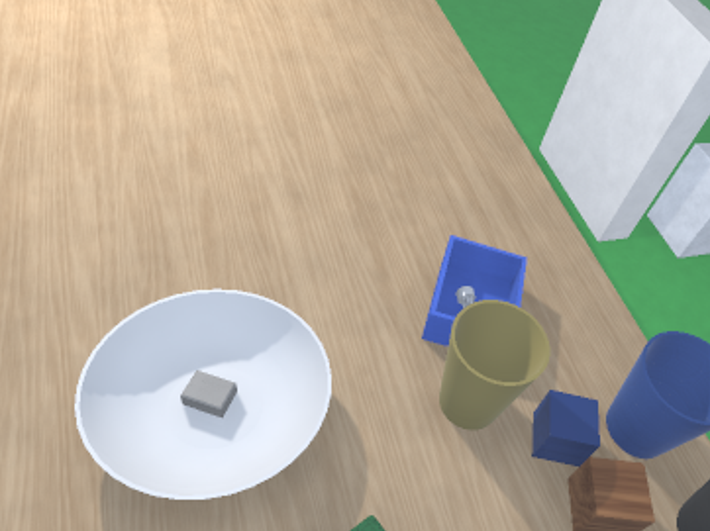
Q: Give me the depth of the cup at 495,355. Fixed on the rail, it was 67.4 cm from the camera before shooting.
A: That's given as 67.4 cm.
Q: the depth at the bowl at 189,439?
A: It's 63.2 cm away.
